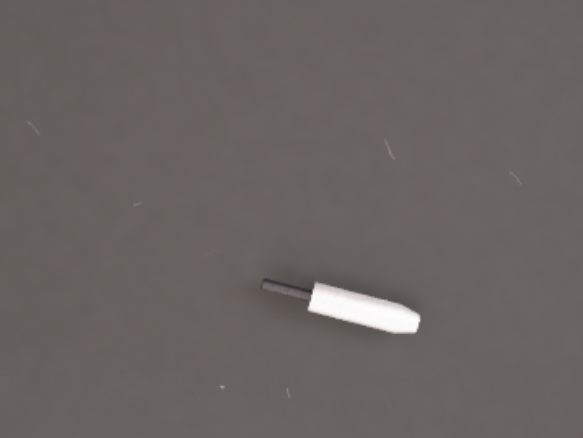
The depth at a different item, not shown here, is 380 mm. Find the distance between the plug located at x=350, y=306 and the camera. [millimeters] 207 mm
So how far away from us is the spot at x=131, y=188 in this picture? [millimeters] 217 mm
